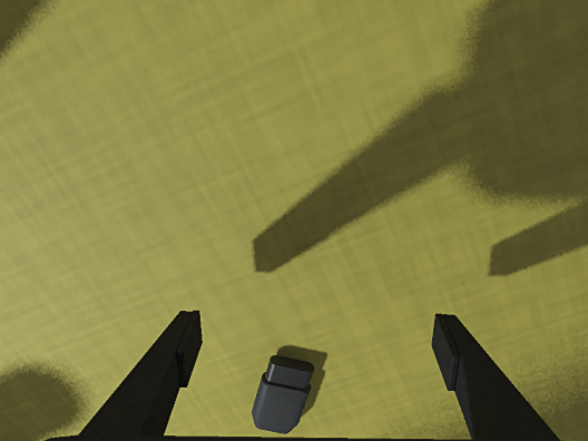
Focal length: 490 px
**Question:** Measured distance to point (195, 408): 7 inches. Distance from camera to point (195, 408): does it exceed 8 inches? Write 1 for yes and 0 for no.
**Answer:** 0

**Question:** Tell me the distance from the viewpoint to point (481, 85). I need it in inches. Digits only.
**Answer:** 5

